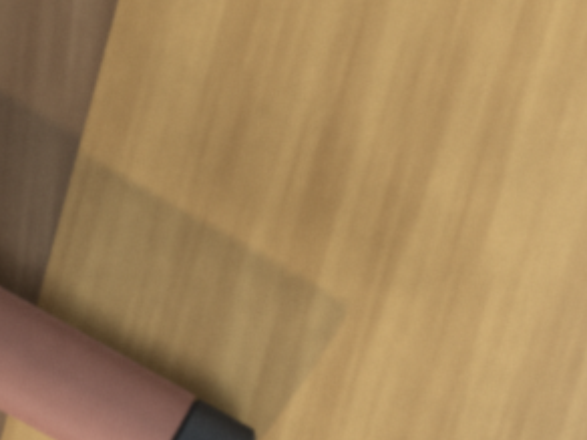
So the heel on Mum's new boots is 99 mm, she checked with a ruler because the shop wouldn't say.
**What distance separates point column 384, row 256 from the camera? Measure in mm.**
Looks like 198 mm.

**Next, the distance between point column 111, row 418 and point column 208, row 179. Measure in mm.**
Somewhere around 41 mm.

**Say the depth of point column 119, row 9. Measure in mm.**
195 mm.

